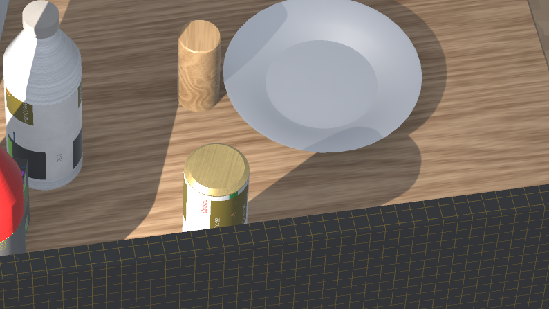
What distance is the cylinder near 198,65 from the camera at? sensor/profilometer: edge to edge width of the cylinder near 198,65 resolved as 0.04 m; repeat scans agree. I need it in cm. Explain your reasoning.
Actual size ≈ 4.0 cm (your figure)
Edge pixels: (178, 65), (220, 65)
Apparent size = 220 − 178 = 42 px
Focal length ≈ 3300 px
Distance from the camera = focal length × actual size ÷ apparent size = 3300 × 4.0 ÷ 42 = 314.3 cm
